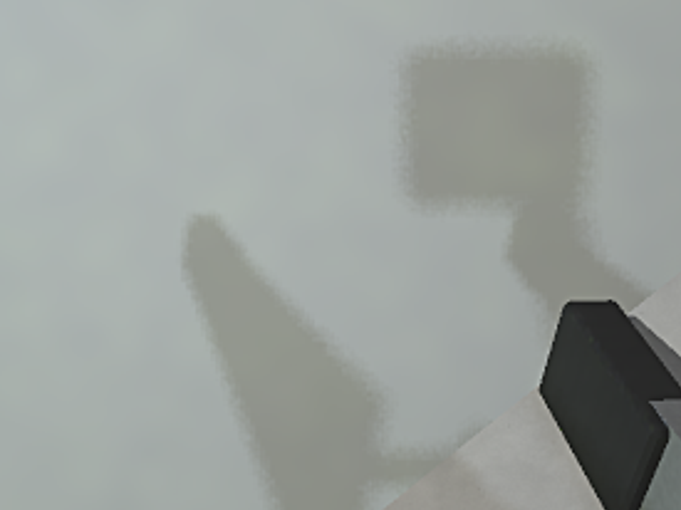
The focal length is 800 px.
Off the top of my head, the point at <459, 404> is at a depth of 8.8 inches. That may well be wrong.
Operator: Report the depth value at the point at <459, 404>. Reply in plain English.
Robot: Looks like 10.1 inches.
